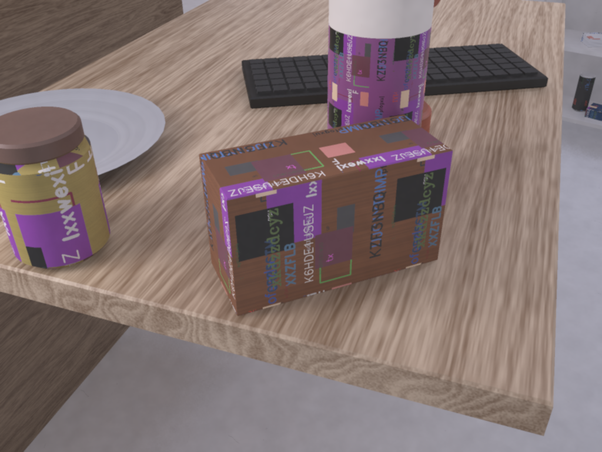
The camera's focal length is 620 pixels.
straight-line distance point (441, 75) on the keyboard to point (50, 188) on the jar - 48.8cm
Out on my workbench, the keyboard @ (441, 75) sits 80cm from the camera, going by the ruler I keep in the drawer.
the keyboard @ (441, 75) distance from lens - 80cm
